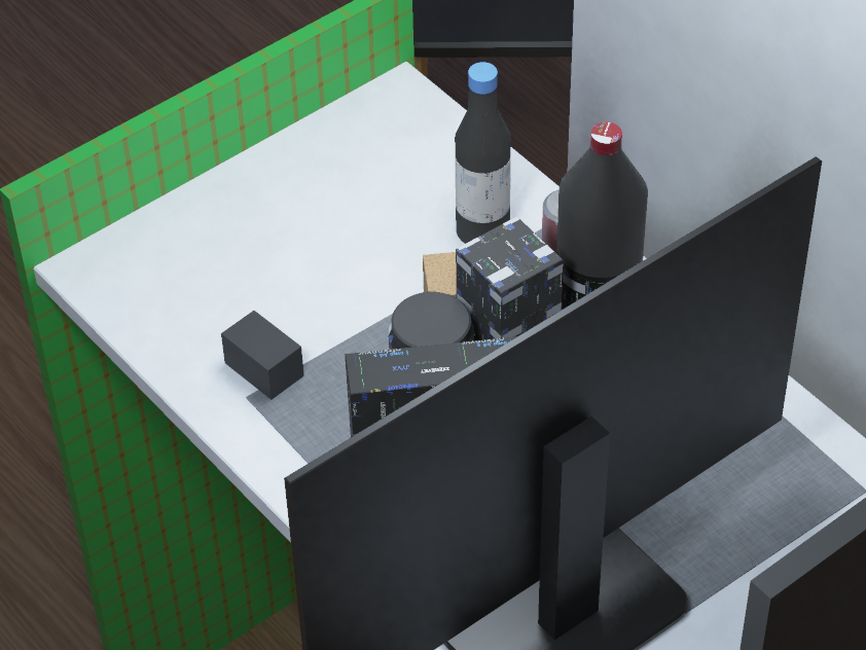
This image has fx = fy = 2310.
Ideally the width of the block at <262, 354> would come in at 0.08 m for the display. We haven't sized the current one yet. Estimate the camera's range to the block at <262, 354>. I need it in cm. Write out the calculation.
Real size ~ 8.9 cm
Endpoints: (229, 328), (296, 381)
Size in the image = sqrt((296 - 229)**2 + (381 - 328)**2) = 85 px
Depth = focal length * real size / size in the image = 2310 * 8.9 / 85 = 241.9 cm
